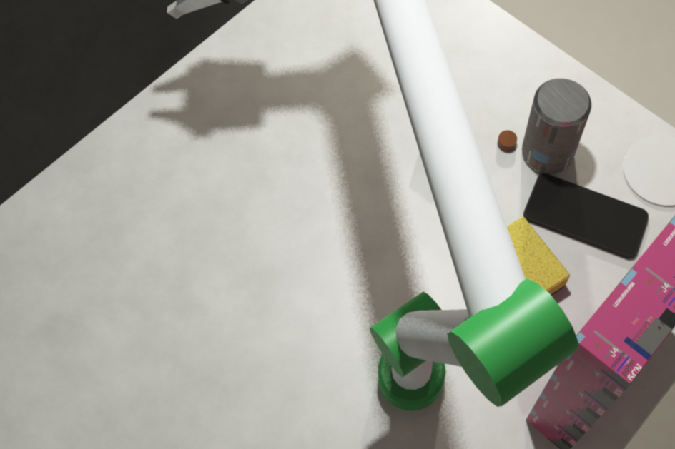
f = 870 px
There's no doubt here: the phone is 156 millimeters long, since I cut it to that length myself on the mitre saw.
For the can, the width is 70 millimeters.
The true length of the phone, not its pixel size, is 156 millimeters.
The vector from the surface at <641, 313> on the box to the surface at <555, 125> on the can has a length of 372 millimeters.
